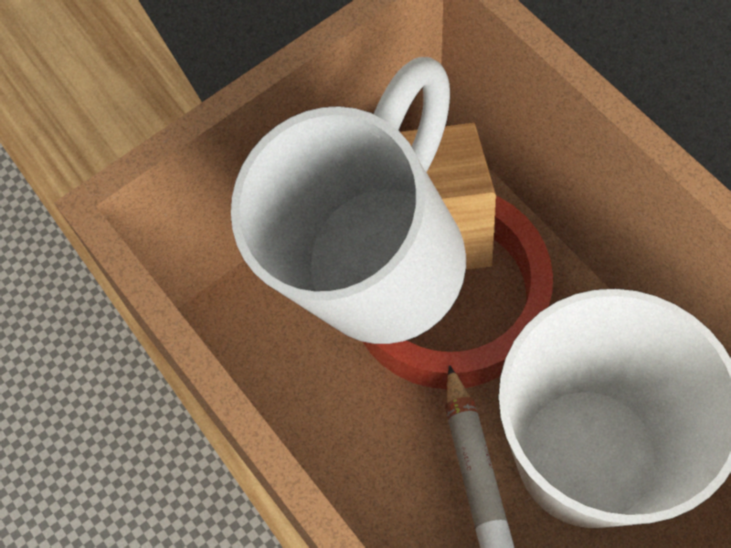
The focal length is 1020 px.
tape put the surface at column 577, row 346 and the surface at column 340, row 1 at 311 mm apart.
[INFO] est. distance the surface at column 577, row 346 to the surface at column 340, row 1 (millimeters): 311
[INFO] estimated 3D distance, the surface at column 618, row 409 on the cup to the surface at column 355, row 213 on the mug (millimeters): 186
